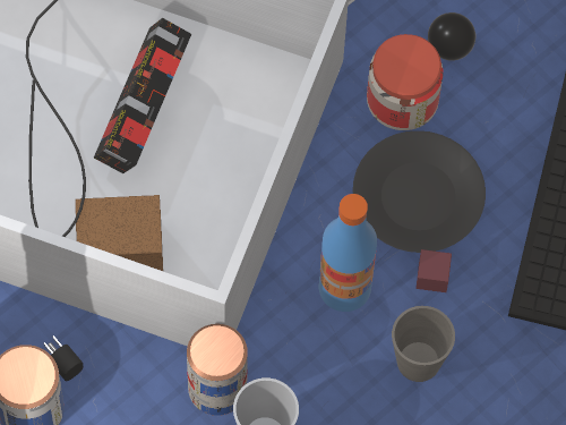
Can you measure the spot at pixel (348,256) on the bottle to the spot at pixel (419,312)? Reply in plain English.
About 0.12 meters, straight-line.
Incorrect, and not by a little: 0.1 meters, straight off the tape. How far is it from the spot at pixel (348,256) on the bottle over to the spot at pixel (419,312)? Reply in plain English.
Straight line: 0.1 meters.
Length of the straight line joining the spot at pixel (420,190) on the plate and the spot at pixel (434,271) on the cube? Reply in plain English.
I get 0.1 meters.
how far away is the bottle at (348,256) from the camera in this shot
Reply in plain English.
The camera is 2.55 meters from the bottle at (348,256).
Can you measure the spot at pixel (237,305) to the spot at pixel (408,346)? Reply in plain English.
0.18 meters
